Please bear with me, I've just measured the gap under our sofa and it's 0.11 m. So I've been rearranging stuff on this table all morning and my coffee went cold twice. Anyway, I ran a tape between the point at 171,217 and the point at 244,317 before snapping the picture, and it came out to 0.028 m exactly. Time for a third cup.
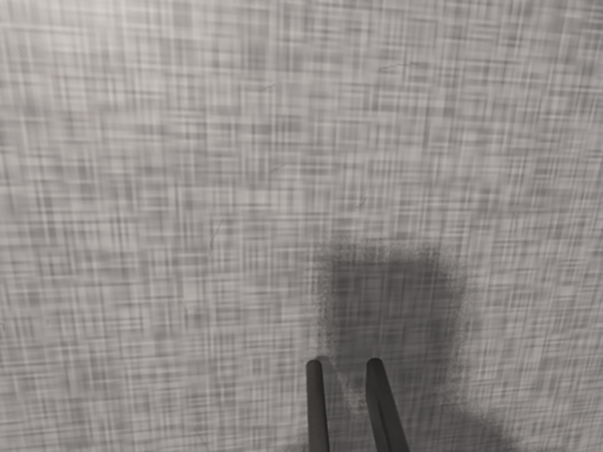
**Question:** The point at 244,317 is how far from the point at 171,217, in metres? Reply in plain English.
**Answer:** The straight-line distance between the point at 171,217 and the point at 244,317 is 0.028 m.

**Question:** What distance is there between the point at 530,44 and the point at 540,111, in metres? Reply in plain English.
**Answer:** The vector from the point at 530,44 to the point at 540,111 has a length of 0.015 m.

